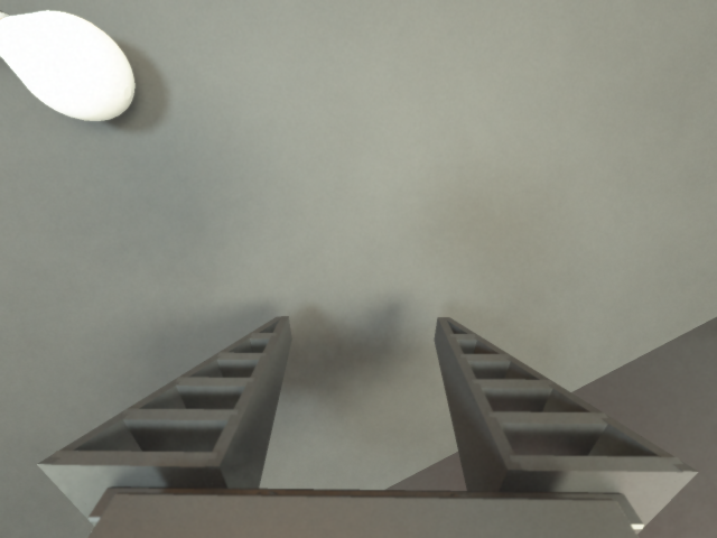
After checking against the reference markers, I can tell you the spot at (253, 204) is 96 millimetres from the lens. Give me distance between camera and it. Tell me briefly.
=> According to the information above, 96 millimetres.
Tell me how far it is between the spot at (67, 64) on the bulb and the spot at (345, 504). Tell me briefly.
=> 95 millimetres
